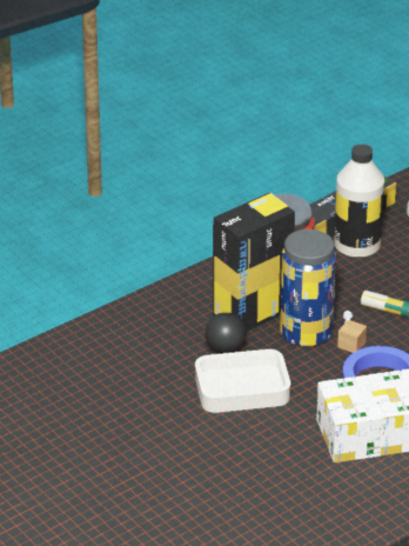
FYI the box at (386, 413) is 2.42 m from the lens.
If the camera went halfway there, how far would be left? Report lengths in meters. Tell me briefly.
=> Going by the figure you gave, it's 1.21 m.
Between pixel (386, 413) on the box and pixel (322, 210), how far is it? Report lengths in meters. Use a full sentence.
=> A straight line from pixel (386, 413) on the box to pixel (322, 210) would be 0.41 m long.
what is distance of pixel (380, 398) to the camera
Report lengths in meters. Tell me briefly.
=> The camera is separated from pixel (380, 398) by 2.44 m.
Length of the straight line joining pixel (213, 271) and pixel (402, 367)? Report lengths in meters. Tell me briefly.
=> From pixel (213, 271) to pixel (402, 367) it is 0.24 m.
